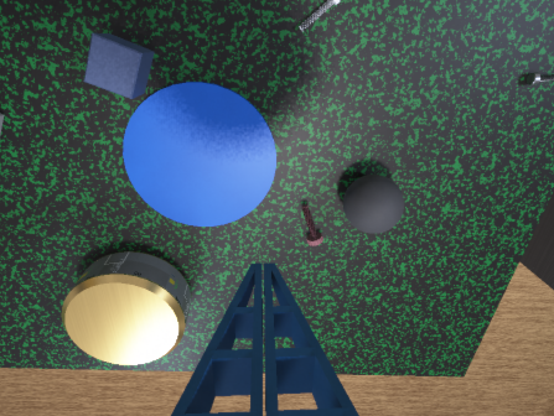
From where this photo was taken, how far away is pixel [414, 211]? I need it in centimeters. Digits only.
25.6
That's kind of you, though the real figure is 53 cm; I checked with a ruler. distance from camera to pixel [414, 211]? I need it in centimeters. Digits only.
53
